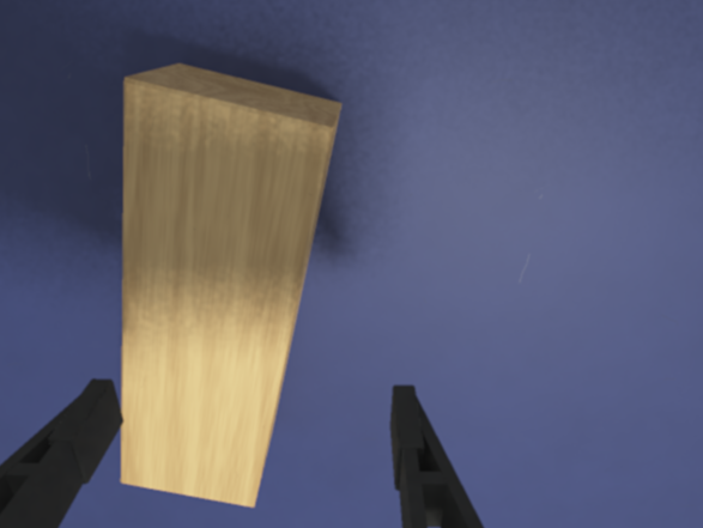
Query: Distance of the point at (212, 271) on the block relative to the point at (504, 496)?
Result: Approximately 18.3 centimeters.
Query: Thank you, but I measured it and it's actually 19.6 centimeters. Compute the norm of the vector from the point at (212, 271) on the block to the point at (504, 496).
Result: 19.6 centimeters.
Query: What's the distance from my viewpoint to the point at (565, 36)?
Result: Approximately 15.1 centimeters.
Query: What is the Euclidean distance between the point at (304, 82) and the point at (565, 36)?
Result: Approximately 8.3 centimeters.
